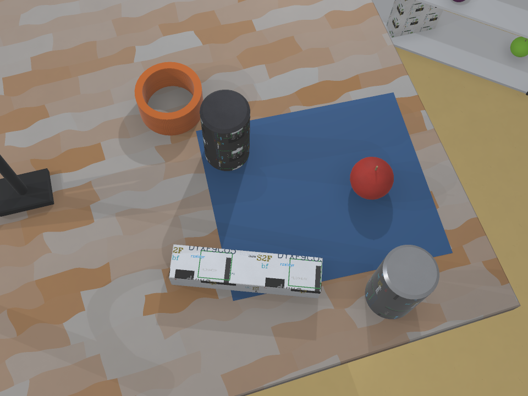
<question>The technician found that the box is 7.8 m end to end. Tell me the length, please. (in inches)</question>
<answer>I think there's been a mix-up: it looks like 7.8 in, not 7.8 m.</answer>
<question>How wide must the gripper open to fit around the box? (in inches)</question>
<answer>~2 in</answer>
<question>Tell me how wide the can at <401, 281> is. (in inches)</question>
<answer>~2.4 in</answer>
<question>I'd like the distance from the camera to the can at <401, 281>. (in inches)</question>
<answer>~27.9 in</answer>
